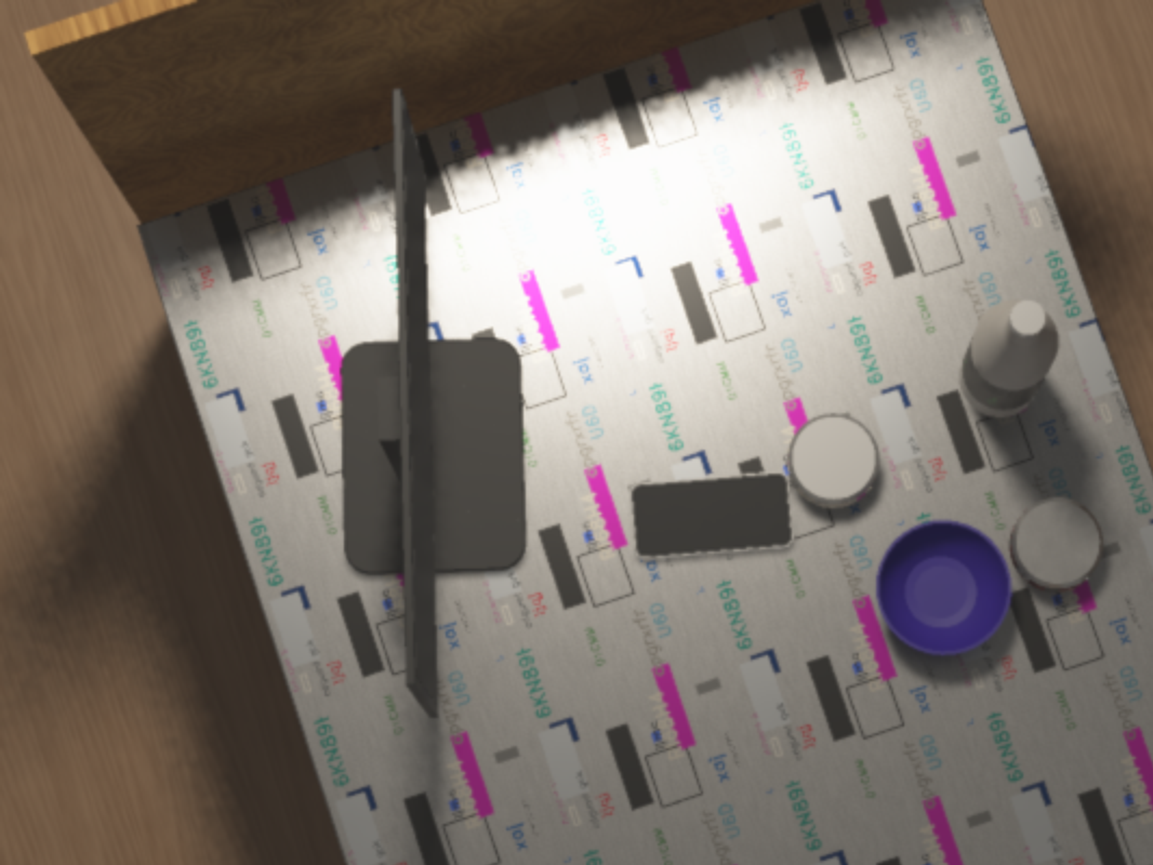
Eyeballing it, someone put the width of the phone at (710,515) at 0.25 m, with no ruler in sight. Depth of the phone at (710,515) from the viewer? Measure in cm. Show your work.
Actual span ≈ 6.9 cm
Endpoints: (708, 479), (714, 552)
Apparent span = √((714 − 708)² + (552 − 479)²) = 73 px
Focal length ≈ 3910 px
Distance from the camera = focal length × actual span / apparent span = 3910 × 6.9 / 73 = 369.6 cm
